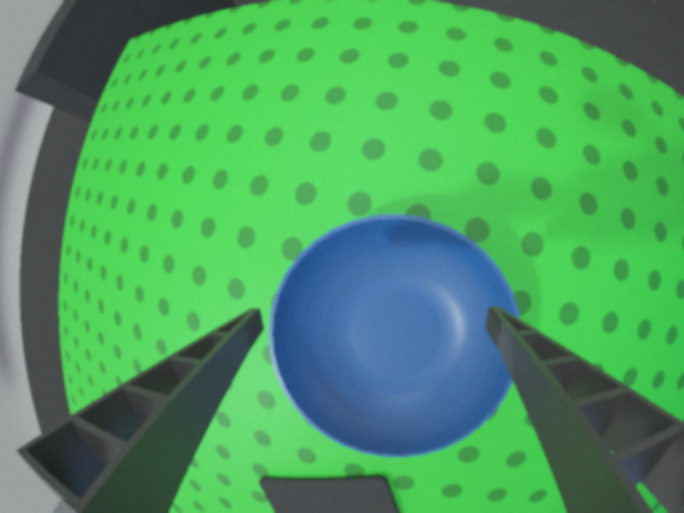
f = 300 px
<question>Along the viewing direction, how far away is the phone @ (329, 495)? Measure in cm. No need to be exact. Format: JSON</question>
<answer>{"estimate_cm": 23}</answer>
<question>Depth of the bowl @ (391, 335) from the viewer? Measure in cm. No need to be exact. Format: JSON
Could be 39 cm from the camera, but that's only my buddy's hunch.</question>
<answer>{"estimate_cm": 22}</answer>
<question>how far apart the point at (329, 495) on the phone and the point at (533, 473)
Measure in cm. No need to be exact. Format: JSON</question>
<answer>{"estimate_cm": 20}</answer>
